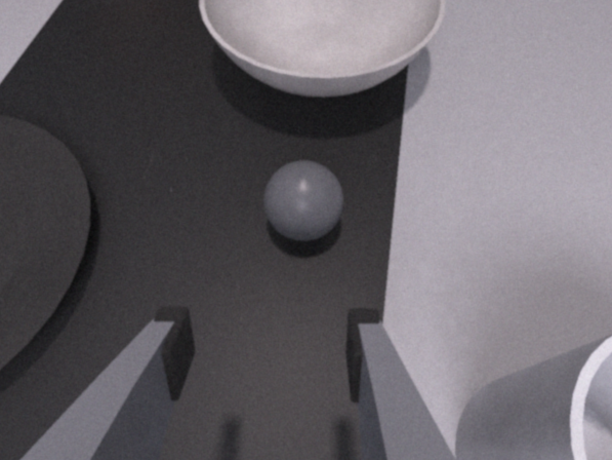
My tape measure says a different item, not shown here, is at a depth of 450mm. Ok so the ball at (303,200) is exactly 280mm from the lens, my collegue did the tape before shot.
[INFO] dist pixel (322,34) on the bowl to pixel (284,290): 285mm.
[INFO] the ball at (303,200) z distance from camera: 280mm.
